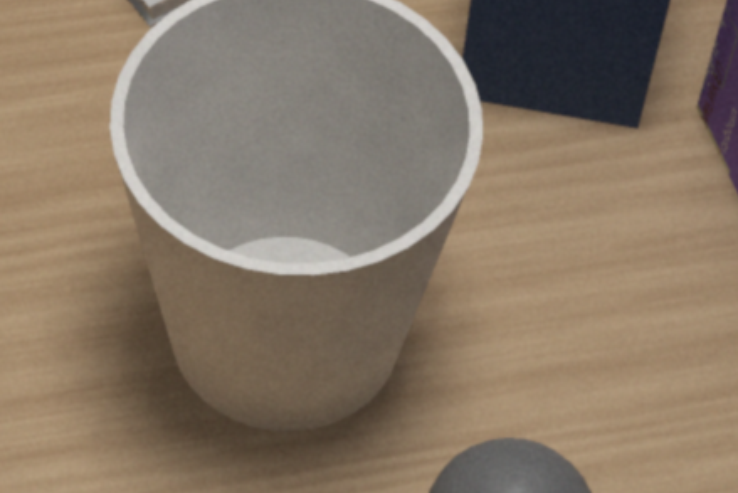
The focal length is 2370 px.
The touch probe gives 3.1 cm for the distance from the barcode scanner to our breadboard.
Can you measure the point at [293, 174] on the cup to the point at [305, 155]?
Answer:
About 0.8 cm.
